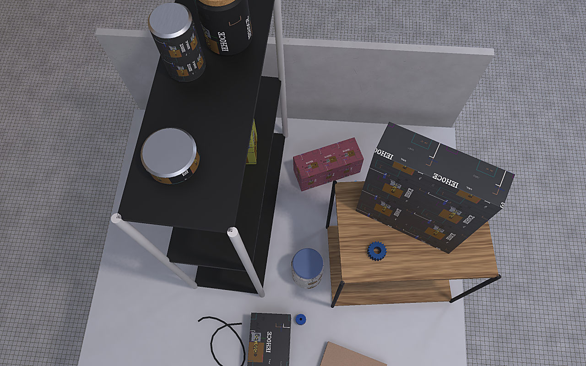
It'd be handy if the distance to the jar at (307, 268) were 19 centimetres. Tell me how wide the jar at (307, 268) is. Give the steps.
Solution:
Distance ≈ 116.7 cm
Edges: (291, 268), (323, 268)
Span in pixels = 323 - 291 = 32 px
Focal length ≈ 490 px
Real span = distance × span in pixels / focal length = 116.7 × 32 / 490 = 7.6 cm
